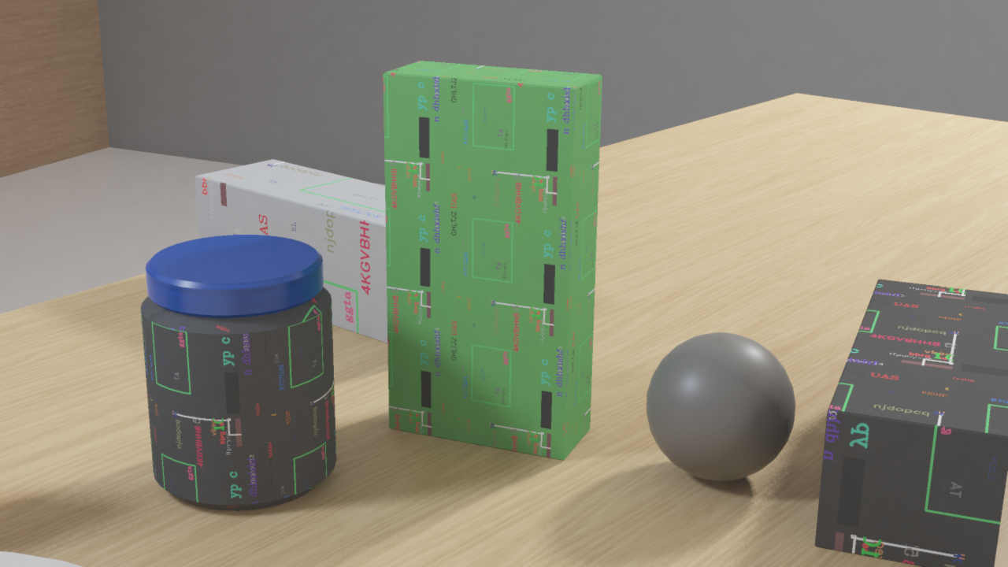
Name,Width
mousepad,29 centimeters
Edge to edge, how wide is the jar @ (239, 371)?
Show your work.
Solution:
Depth ≈ 58.2 cm
Opposite edges: (146, 379), (333, 365)
Apparent span = √((333 − 146)² + (379 − 365)²) = 188 px
Focal length ≈ 1350 px
Physical span = depth × apparent span ÷ focal length = 58.2 × 188 ÷ 1350 = 8.1 cm
